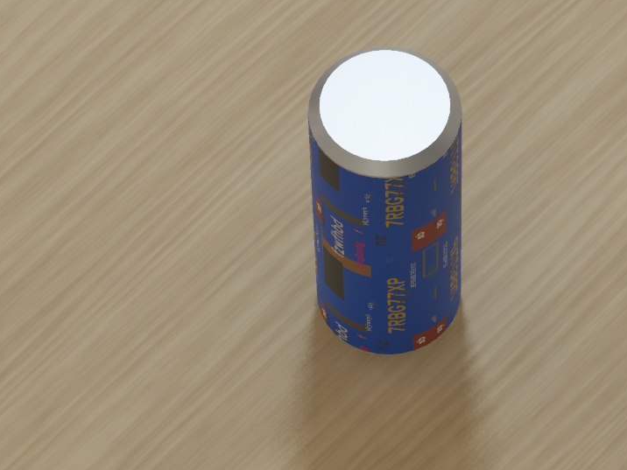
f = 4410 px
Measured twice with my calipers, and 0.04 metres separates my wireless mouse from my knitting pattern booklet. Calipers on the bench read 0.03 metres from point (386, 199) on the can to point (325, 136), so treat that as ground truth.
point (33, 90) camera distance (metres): 1.63
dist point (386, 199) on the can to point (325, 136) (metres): 0.03
